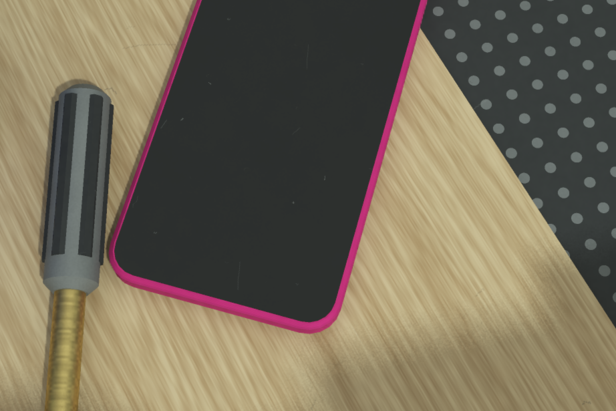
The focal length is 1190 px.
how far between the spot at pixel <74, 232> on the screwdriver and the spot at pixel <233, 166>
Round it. about 5 cm
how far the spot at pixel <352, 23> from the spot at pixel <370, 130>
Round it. about 4 cm
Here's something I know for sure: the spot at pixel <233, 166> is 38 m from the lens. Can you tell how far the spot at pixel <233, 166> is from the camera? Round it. It looks closer to 38 cm, so I'd double-check that 38 m.
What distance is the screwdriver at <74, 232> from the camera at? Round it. about 37 cm
